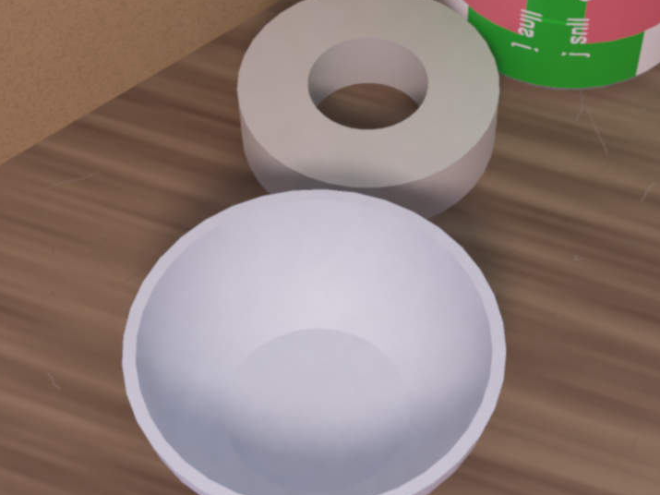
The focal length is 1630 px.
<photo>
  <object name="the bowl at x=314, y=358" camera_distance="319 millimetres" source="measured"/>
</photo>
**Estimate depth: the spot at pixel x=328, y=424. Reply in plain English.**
It's 311 millimetres away.

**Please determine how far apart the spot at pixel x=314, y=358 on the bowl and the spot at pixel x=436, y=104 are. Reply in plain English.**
It comes to 61 millimetres.

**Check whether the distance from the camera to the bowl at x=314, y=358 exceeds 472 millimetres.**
no

